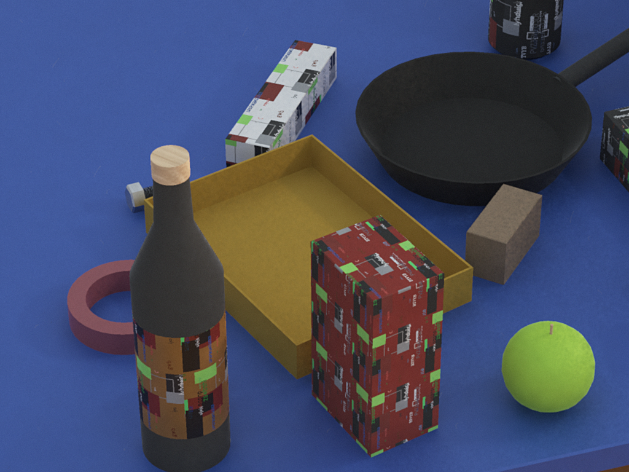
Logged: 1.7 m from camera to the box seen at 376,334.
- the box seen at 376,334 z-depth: 1.7 m
